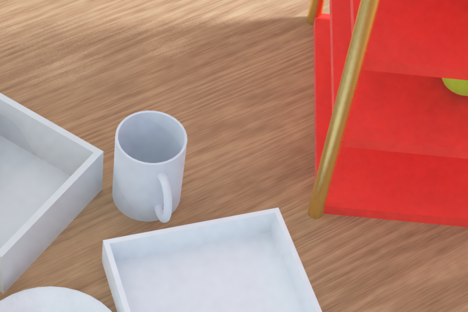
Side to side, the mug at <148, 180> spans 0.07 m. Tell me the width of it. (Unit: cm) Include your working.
Actual size ≈ 7.0 cm (your figure)
There's nothing to calculate: the width is 7.0 cm.
